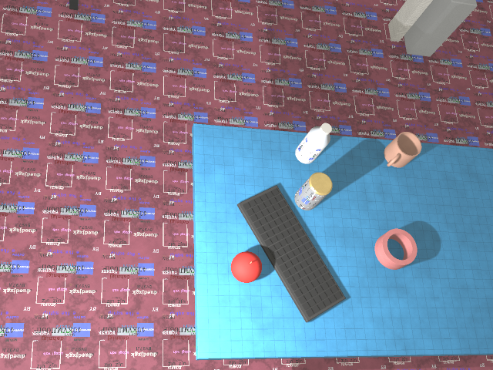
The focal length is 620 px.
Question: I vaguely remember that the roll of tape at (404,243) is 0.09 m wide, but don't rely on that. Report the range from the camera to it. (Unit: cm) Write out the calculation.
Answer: Actual size ≈ 11.3 cm
Opposite edges: (377, 257), (413, 240)
Apparent size = sqrt((413 - 377)^2 + (257 - 240)^2) = 40 px
Depth = focal length * actual size / apparent size = 620 * 11.3 / 40 = 175.2 cm
